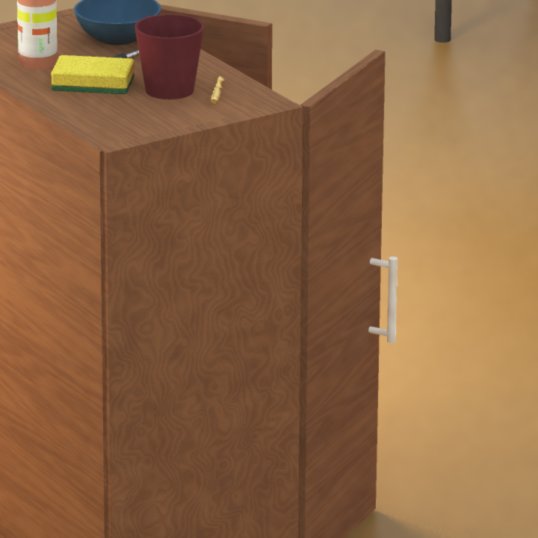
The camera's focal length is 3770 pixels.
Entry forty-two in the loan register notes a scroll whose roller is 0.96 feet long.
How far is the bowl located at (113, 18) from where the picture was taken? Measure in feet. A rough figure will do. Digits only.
15

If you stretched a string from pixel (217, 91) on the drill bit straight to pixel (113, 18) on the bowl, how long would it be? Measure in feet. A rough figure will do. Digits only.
1

